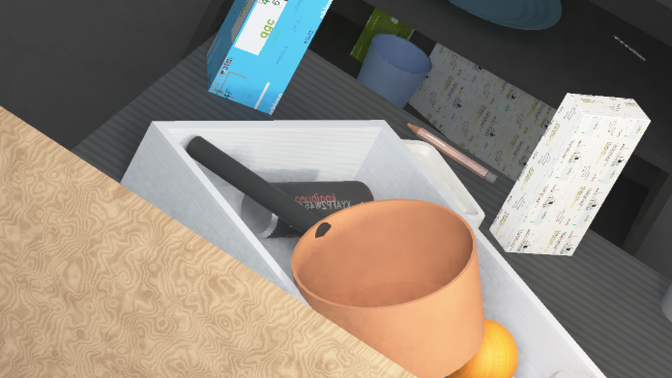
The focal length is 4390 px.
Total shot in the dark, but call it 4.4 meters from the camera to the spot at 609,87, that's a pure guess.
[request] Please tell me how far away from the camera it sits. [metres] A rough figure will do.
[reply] 5.9
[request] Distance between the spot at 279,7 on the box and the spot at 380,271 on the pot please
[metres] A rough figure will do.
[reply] 0.3
